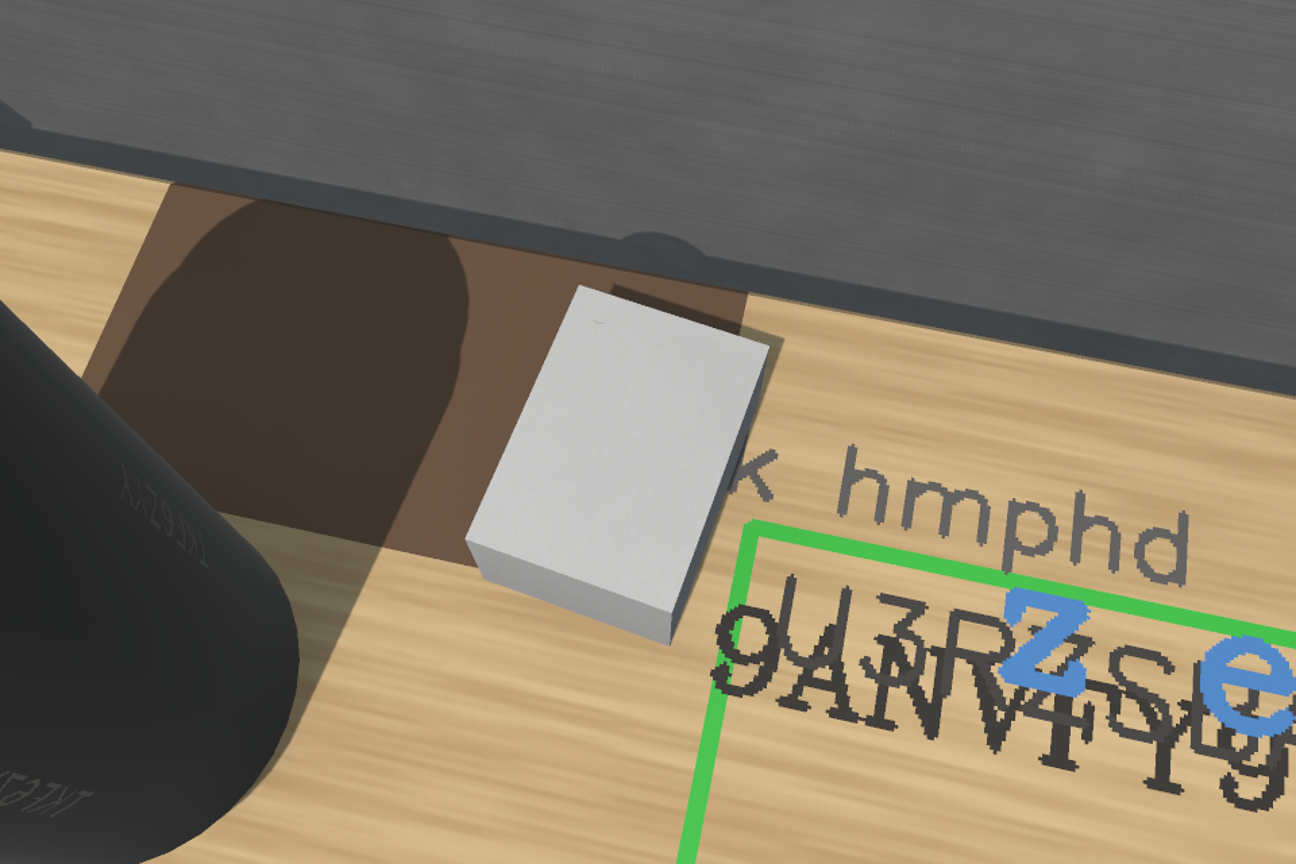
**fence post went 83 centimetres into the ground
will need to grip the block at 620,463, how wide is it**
4.2 centimetres

